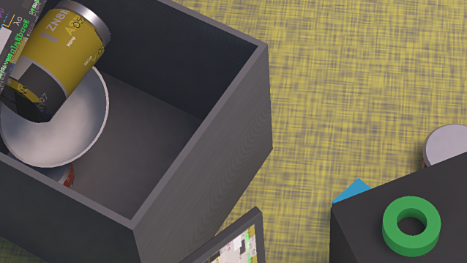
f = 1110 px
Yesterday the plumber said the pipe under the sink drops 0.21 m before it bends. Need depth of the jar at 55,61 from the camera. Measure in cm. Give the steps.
True size ~ 14.5 cm
Edge pixels: (12, 111), (91, 11)
Size in pixels = sqrt((91 - 12)**2 + (111 - 11)**2) = 127 px
Depth = focal length * true size / size in pixels = 1110 * 14.5 / 127 = 126.7 cm
